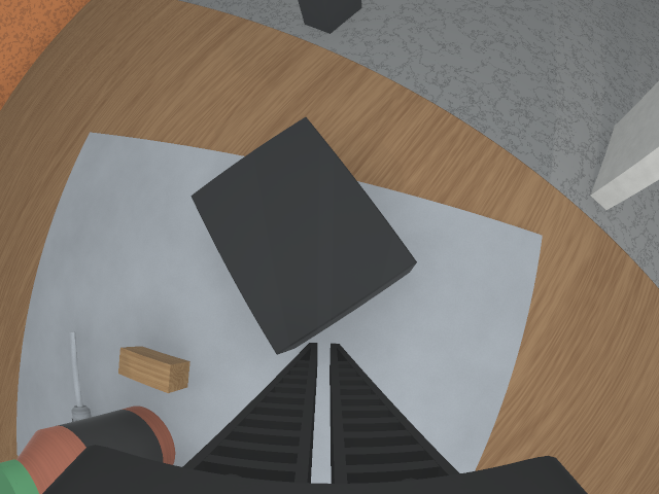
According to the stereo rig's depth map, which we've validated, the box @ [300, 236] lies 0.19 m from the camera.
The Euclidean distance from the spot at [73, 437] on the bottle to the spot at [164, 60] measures 0.384 m.
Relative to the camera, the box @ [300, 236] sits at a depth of 0.19 m.
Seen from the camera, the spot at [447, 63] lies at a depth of 1.517 m.
